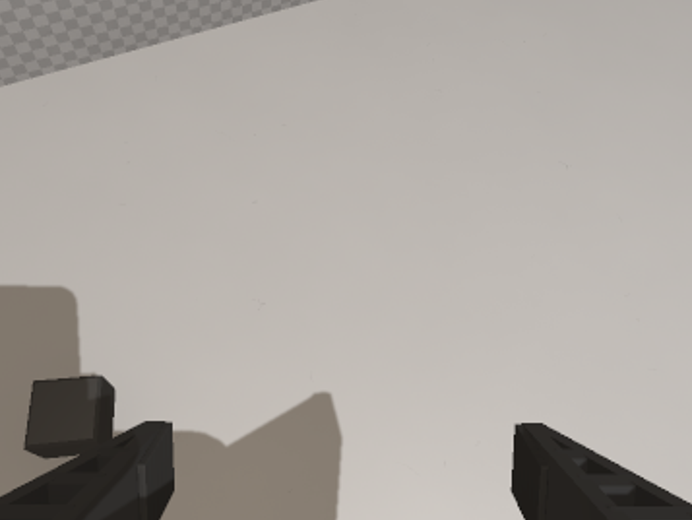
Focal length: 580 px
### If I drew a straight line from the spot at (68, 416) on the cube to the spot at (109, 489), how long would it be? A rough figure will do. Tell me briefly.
I get 10 cm.

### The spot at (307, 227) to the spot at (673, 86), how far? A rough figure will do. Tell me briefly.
About 22 cm.

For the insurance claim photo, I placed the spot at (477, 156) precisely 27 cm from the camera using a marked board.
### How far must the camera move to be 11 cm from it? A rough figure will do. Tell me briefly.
That comes to 16 cm.

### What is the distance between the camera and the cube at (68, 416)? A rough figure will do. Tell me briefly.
Depth: 18 cm.

